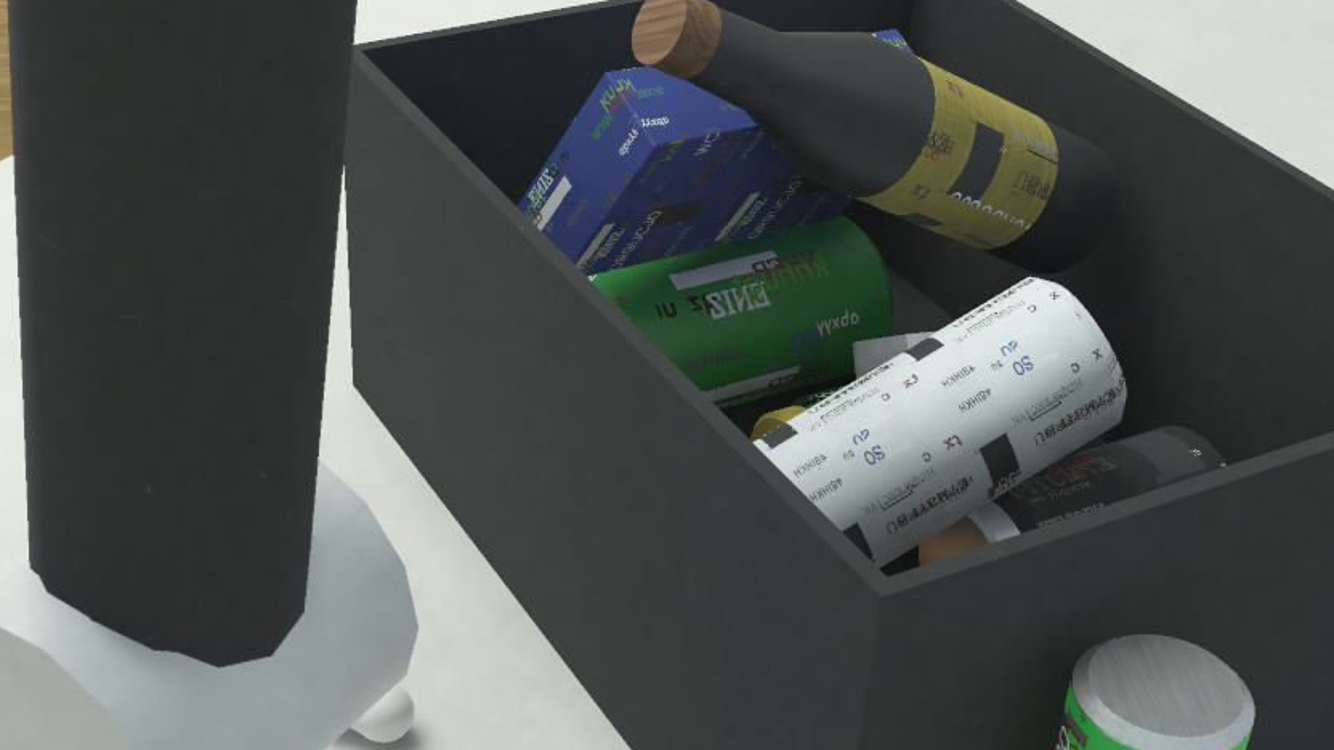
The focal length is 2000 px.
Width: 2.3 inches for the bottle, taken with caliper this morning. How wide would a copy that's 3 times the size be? Going by the figure you gave, it's 6.9 inches.
